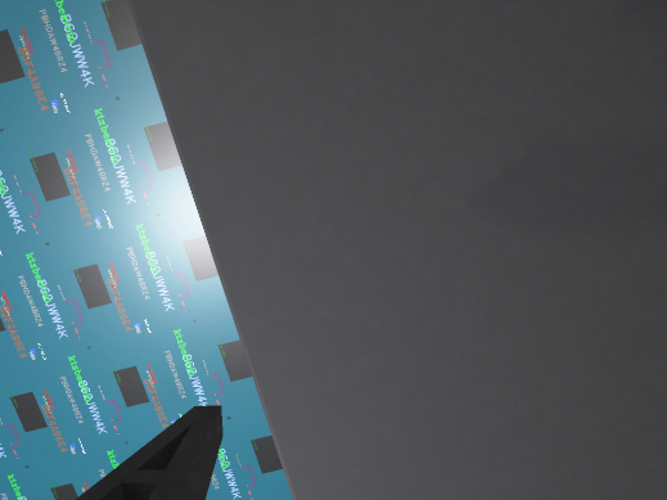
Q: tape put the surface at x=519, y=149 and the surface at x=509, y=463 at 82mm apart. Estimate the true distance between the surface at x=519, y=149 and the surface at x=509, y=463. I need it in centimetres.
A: No need to estimate: it's 8.2 centimetres.
